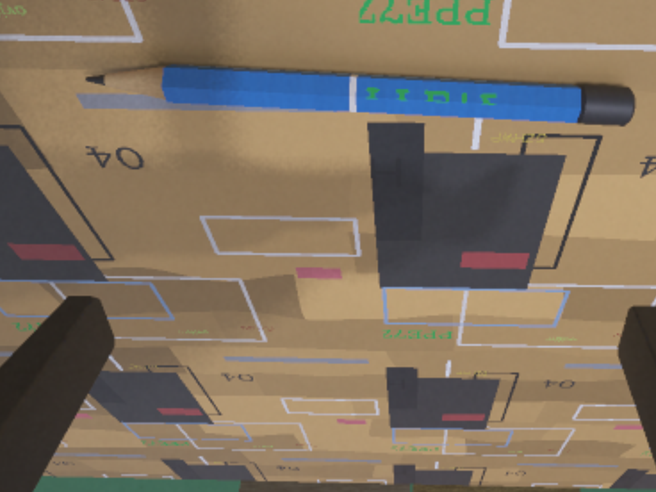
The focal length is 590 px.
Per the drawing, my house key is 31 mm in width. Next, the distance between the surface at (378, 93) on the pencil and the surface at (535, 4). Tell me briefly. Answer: Just about 42 mm.
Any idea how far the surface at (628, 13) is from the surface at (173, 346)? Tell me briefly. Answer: Just about 240 mm.
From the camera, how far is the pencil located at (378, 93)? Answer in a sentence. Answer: I'd say 141 mm.
